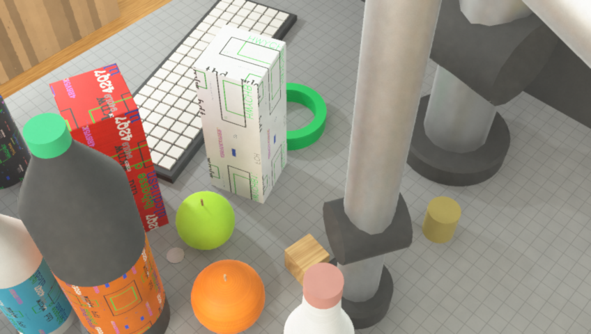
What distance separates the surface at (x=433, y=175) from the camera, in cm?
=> 80.8
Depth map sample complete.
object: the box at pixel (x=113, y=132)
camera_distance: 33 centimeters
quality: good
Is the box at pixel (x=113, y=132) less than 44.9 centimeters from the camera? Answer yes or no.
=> Yes.
